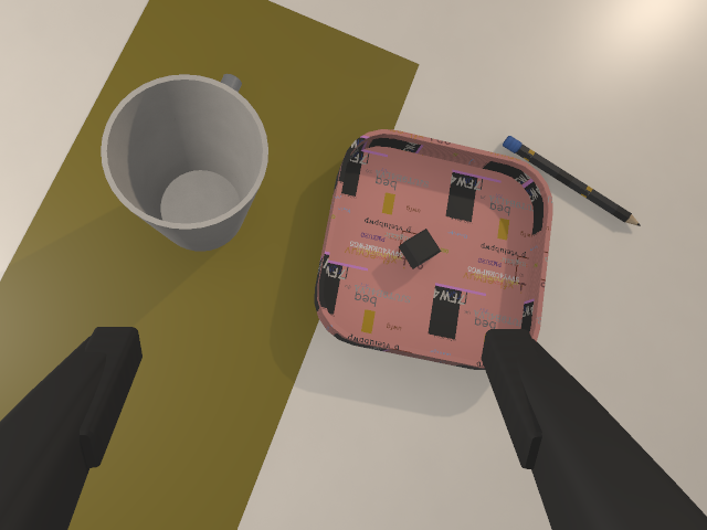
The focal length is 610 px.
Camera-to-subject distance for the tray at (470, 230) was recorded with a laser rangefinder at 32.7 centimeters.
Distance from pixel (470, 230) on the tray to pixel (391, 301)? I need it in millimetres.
Approx. 59 mm
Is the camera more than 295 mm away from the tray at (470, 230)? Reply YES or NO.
YES
